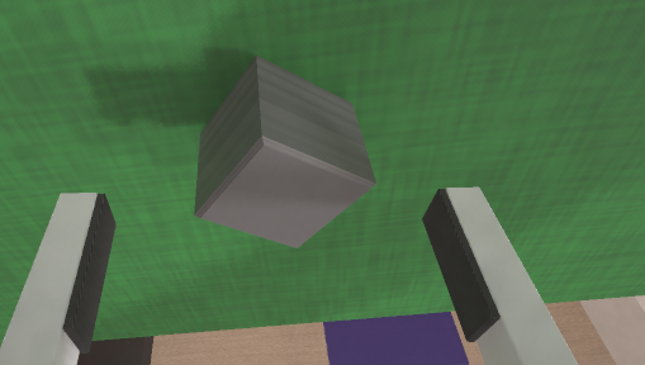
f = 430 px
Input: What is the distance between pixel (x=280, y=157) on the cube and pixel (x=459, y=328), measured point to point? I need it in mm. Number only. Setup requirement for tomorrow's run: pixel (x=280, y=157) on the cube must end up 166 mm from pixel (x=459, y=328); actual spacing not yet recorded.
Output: 2544
